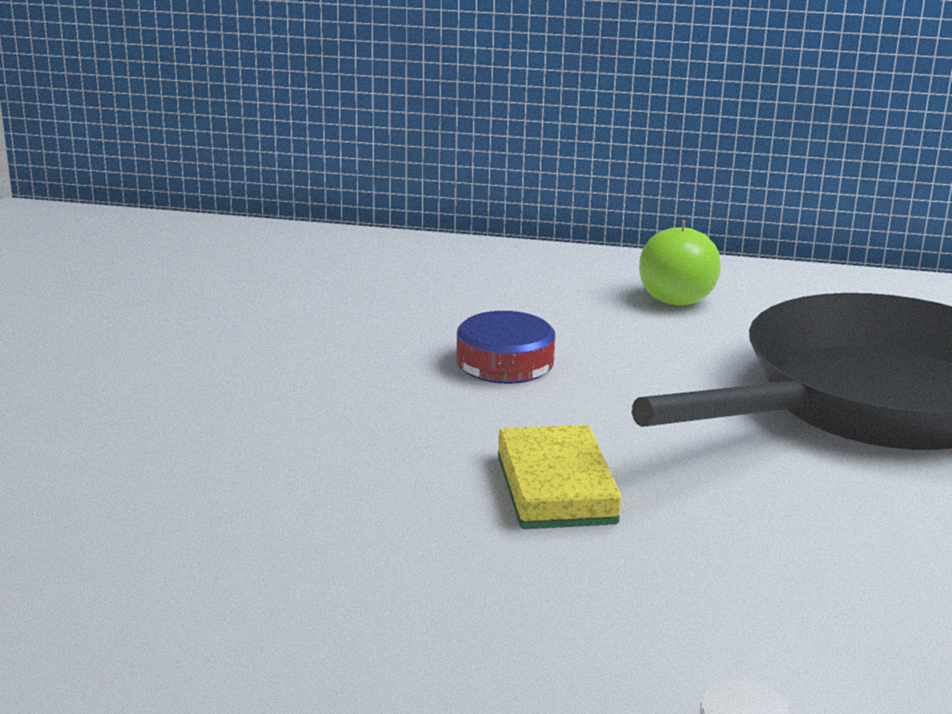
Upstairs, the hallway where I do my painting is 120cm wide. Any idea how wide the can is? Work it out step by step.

Depth ≈ 116.6 cm
Opposite edges: (456, 347), (554, 347)
Apparent size = 554 - 456 = 98 px
Focal length ≈ 1380 px
Real size = depth * apparent size / focal length = 116.6 * 98 / 1380 = 8.3 cm
